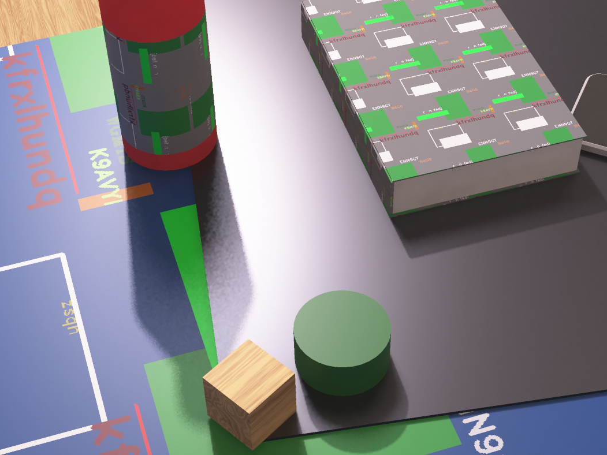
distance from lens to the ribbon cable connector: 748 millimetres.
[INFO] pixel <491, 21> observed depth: 899 millimetres
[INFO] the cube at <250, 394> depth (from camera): 678 millimetres
